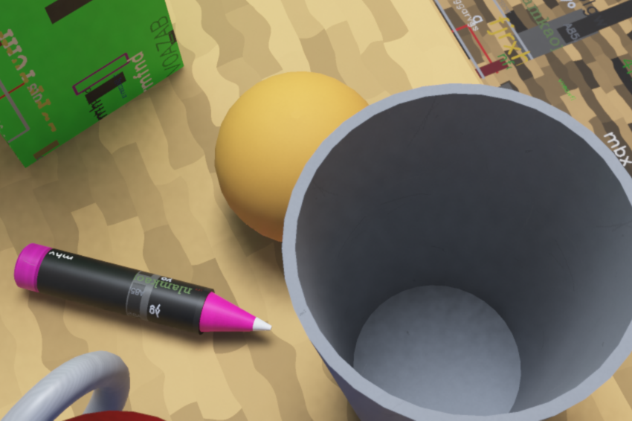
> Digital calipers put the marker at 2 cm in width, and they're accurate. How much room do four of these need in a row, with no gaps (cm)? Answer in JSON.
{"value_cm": 8}
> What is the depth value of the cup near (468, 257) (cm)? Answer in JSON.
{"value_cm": 41.9}
